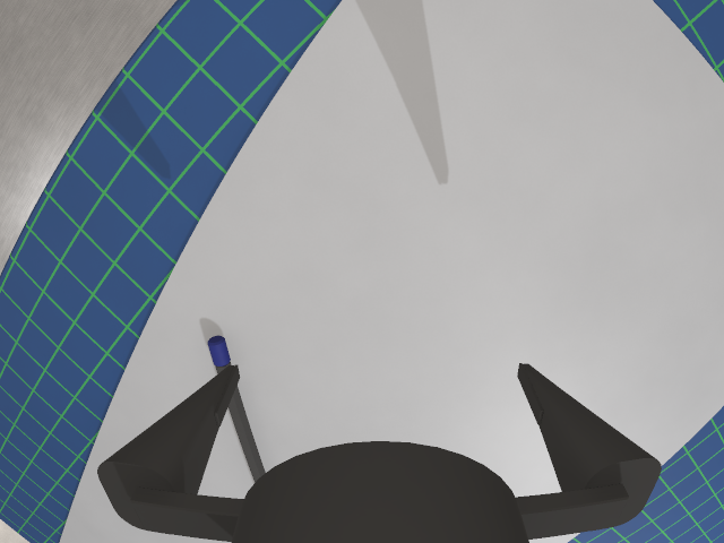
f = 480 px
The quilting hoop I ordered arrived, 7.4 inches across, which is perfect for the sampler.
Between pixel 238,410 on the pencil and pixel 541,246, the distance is 6.7 inches.
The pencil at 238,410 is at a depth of 9.3 inches.
